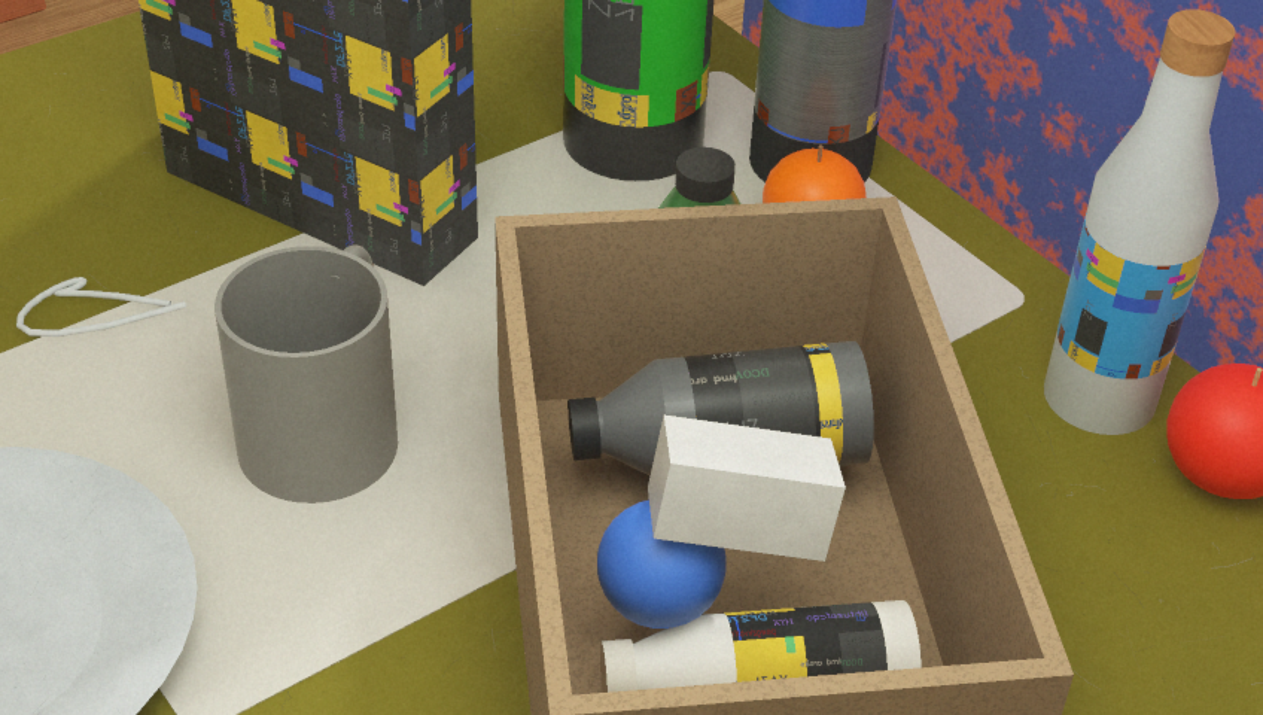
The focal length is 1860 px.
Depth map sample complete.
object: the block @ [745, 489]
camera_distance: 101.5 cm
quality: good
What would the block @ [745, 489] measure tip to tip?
10.6 cm.
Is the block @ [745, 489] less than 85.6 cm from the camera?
No.
